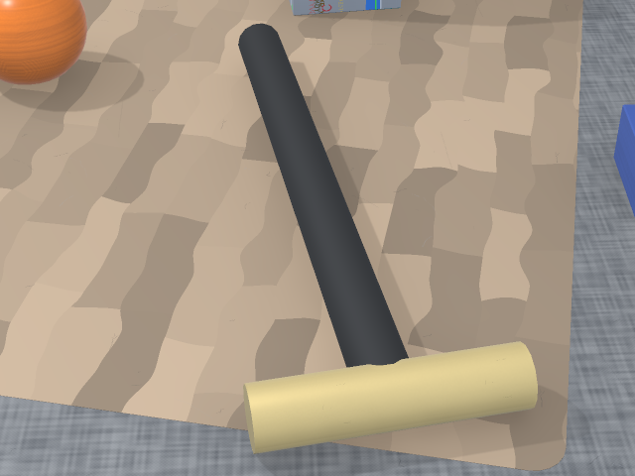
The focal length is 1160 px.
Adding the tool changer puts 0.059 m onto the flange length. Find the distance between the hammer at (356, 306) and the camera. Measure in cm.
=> roughly 47.2 centimetres
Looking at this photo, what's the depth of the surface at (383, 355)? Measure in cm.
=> roughly 44.9 centimetres
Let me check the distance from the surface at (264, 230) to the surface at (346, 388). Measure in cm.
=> roughly 14.2 centimetres
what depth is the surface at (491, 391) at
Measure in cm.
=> roughly 44.1 centimetres
